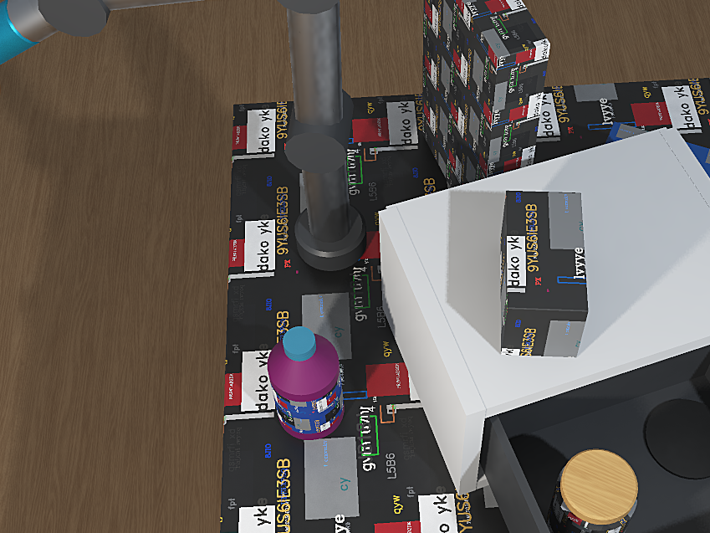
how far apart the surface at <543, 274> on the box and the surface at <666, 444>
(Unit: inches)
10.7 inches
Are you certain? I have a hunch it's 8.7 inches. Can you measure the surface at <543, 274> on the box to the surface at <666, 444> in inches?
10.7 inches
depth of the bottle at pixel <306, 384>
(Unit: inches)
38.9 inches
